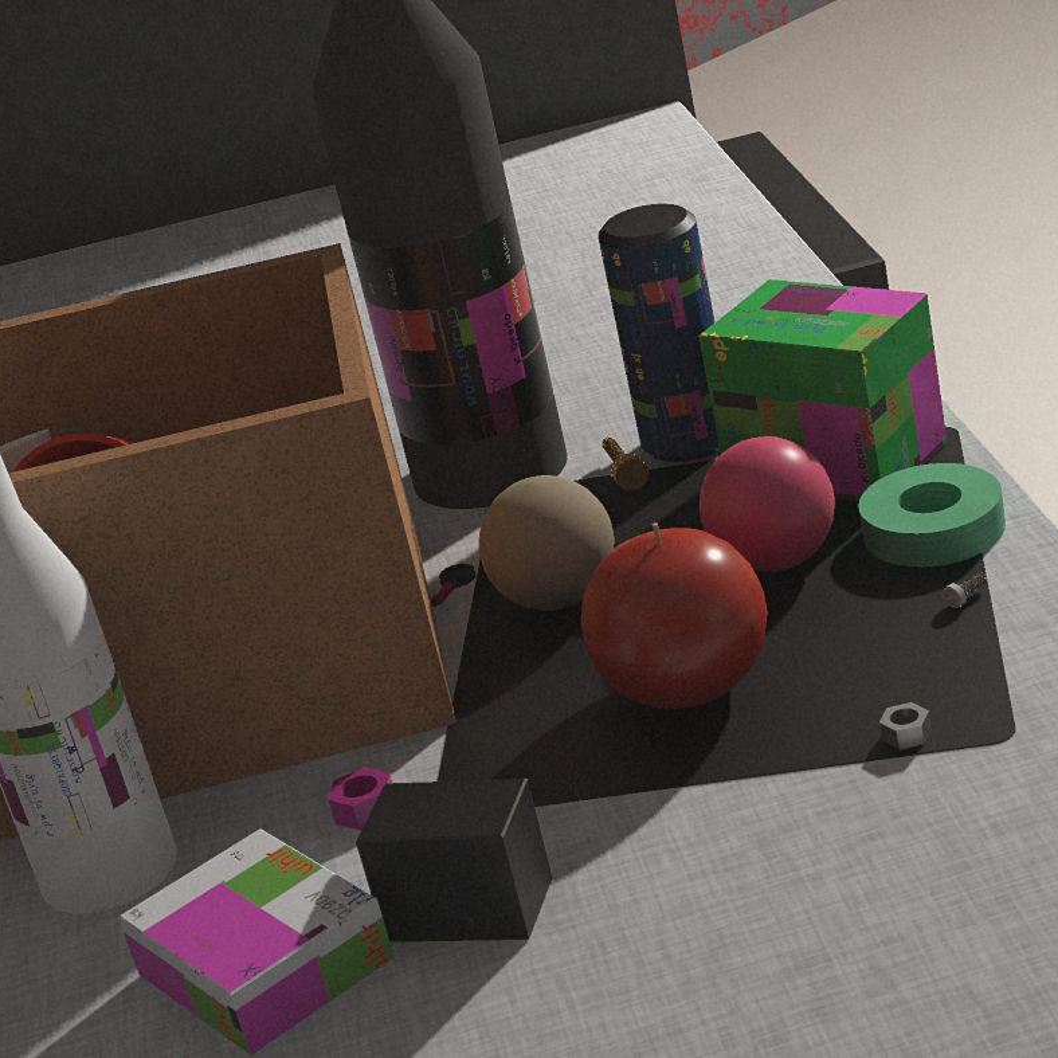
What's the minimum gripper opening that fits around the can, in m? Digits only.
0.051
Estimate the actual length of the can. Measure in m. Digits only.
0.141
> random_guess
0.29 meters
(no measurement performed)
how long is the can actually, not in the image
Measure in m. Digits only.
0.141
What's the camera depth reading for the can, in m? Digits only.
1.242
